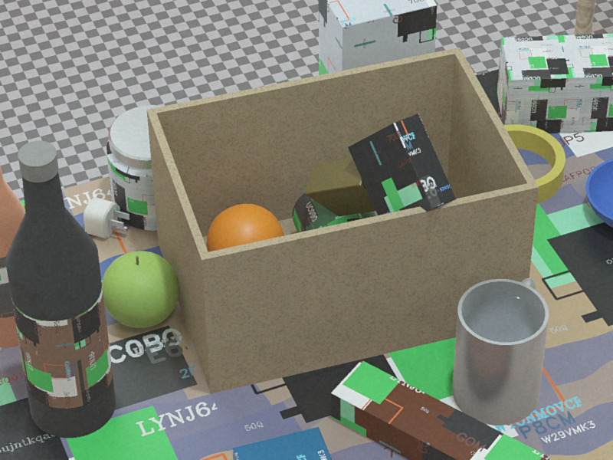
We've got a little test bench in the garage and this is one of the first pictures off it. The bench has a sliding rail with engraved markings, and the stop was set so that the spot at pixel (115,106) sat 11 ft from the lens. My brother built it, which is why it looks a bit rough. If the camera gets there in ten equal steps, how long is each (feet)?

1.1 ft

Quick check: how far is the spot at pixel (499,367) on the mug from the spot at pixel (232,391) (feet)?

0.8 ft

